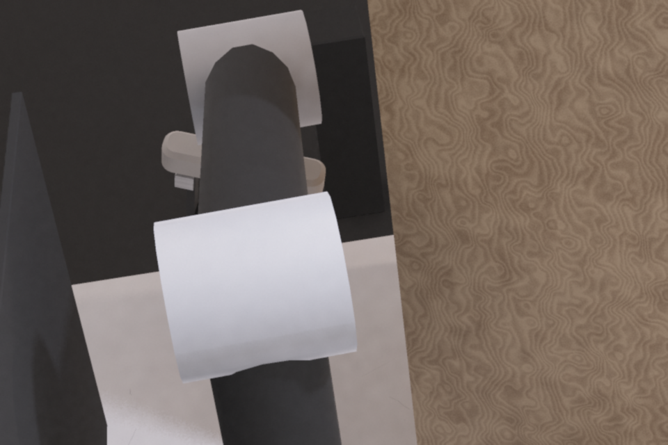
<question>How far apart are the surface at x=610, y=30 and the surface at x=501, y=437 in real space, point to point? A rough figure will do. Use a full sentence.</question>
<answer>The straight-line distance between the surface at x=610, y=30 and the surface at x=501, y=437 is 41 cm.</answer>
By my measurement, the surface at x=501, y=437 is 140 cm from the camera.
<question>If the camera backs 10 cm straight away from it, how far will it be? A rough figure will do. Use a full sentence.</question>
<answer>That comes to 150 cm.</answer>
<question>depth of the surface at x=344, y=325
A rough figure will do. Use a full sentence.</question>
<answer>The range from the camera to the surface at x=344, y=325 is 103 cm.</answer>
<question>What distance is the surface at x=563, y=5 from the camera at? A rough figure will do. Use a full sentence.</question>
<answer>The z-distance from the camera to the surface at x=563, y=5 is 113 cm.</answer>
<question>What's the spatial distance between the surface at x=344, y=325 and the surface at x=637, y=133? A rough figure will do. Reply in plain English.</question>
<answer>Straight-line distance, the surface at x=344, y=325 to the surface at x=637, y=133: 28 cm.</answer>
